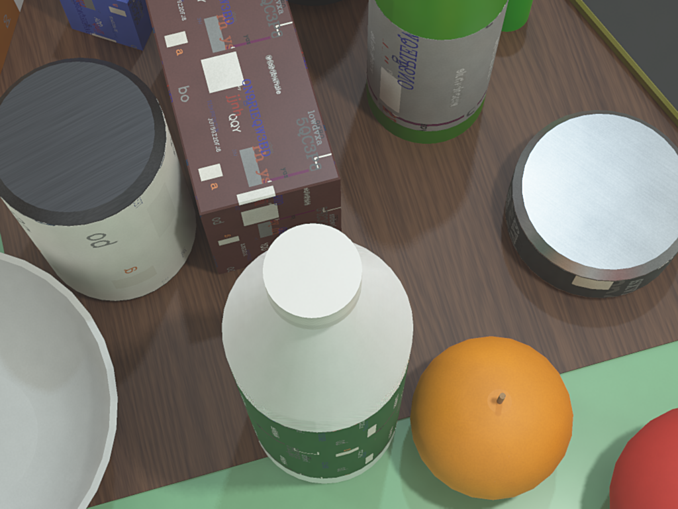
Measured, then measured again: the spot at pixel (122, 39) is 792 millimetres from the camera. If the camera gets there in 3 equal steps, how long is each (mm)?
264 millimetres
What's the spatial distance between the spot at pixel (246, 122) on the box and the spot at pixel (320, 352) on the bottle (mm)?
206 millimetres
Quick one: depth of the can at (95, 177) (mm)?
615 millimetres
